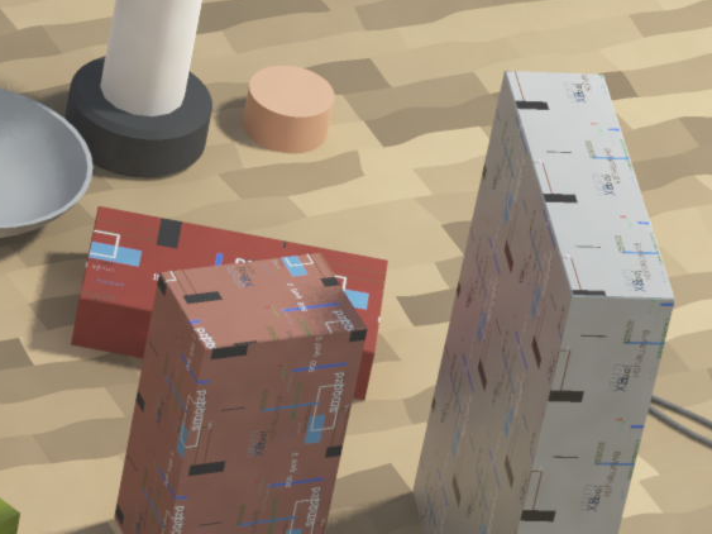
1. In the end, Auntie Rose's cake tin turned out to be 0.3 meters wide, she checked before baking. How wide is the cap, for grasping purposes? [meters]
0.05 meters
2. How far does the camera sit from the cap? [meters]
3.89 meters
